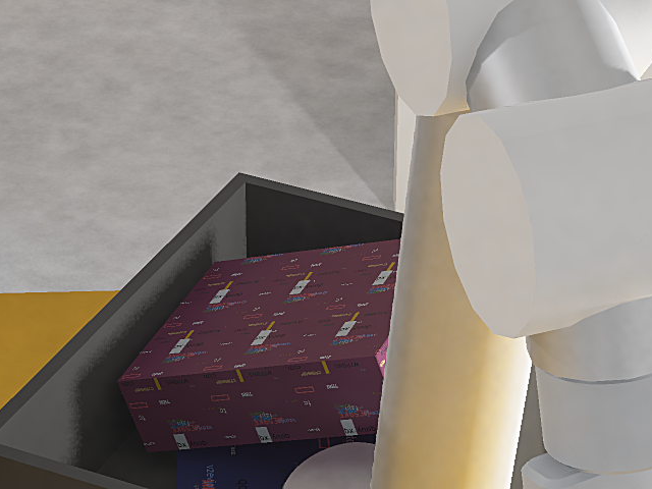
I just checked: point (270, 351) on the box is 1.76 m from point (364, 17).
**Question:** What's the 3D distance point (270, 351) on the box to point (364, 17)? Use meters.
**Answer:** 1.76 m

